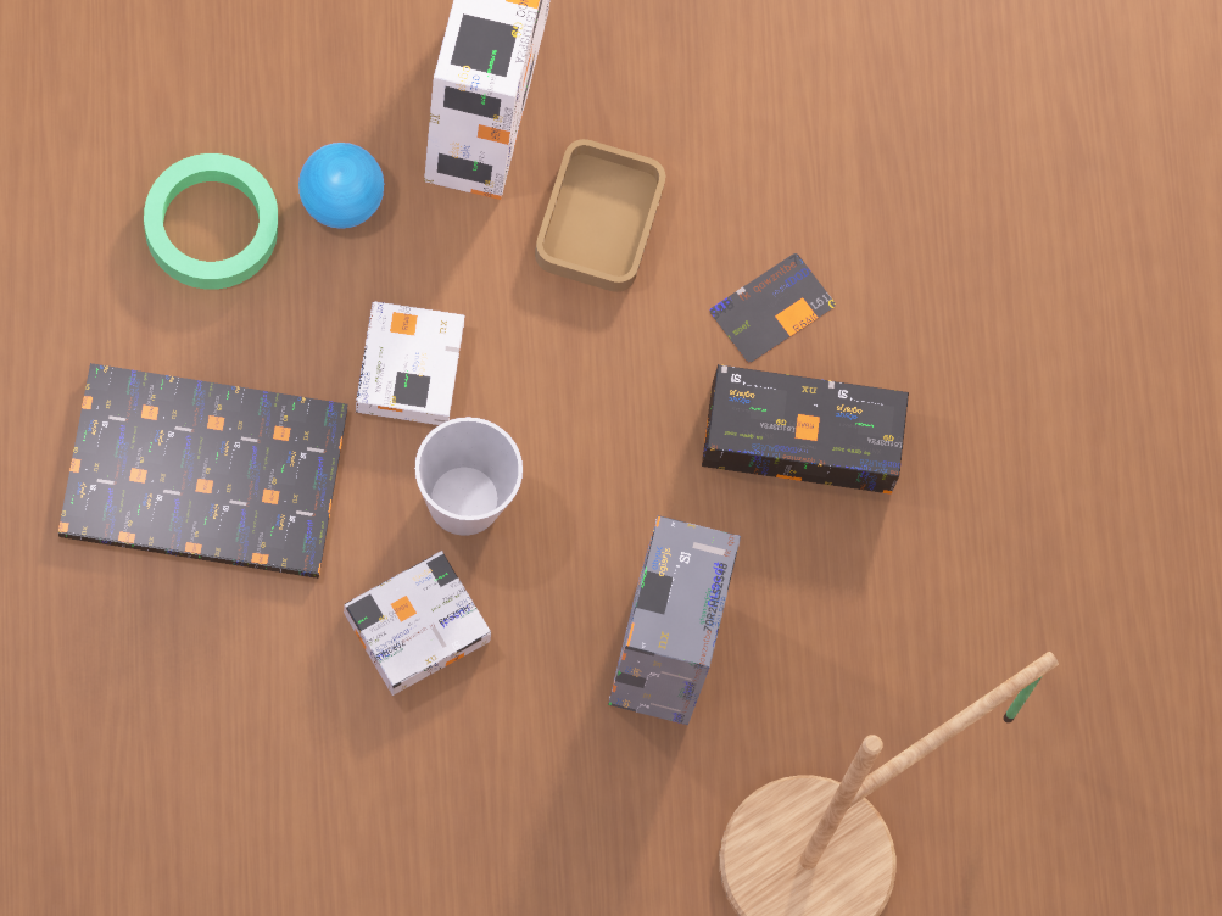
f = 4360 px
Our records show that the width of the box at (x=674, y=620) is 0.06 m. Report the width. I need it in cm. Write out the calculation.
Real span = 6.0 cm (as stated)
Answer: 6.0 cm
